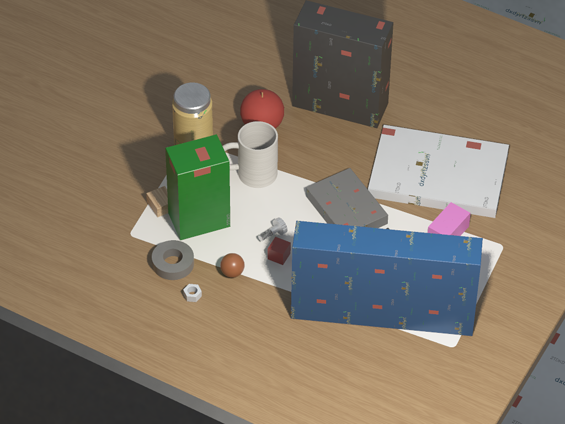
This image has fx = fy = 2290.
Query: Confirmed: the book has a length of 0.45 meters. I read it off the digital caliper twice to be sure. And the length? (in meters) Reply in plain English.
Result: The overall length of the book works out to 0.45 meters.
